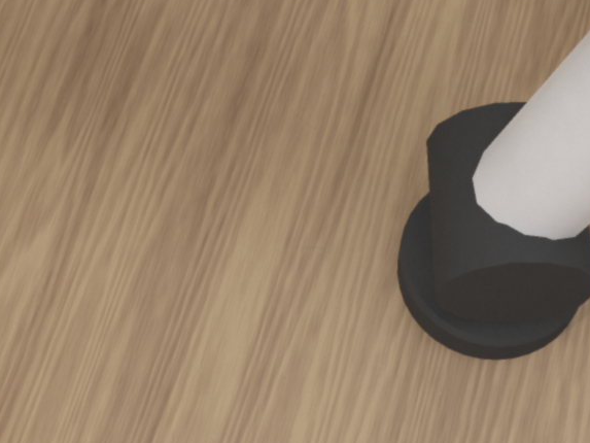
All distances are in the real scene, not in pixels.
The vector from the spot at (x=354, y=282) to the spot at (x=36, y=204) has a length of 234 mm.
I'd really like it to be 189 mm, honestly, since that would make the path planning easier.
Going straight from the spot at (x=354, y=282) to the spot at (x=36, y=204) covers 234 mm.
